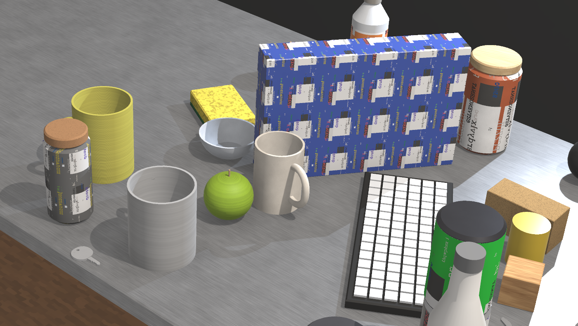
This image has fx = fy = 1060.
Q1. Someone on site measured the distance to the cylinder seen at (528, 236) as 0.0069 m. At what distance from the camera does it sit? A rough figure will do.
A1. It looks closer to 1.4 m, so I'd double-check that 0.0069 m.

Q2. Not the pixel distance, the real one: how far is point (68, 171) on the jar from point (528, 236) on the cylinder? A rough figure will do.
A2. That's roughly 0.6 m.

